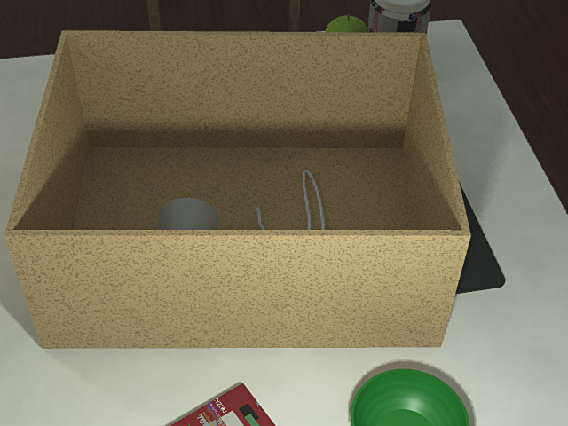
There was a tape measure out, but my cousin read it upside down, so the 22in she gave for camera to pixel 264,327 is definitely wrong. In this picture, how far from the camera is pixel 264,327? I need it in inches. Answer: 32in from the camera.
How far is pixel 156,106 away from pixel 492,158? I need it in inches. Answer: It's about 16in.
